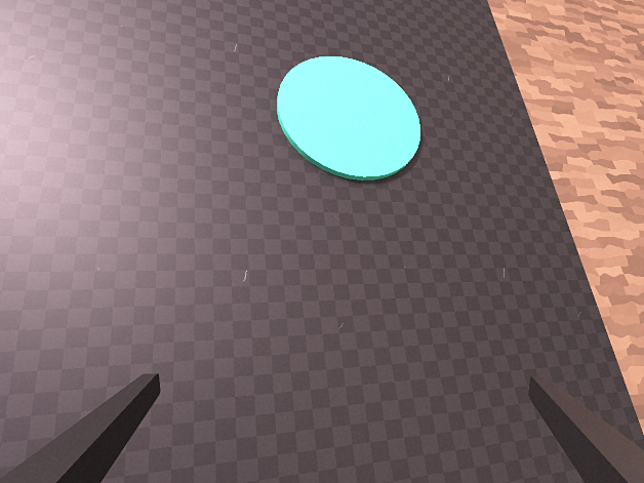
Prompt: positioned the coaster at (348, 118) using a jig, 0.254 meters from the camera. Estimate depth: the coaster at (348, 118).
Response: 0.254 meters

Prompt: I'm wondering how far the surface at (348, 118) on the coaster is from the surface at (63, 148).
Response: 0.141 meters

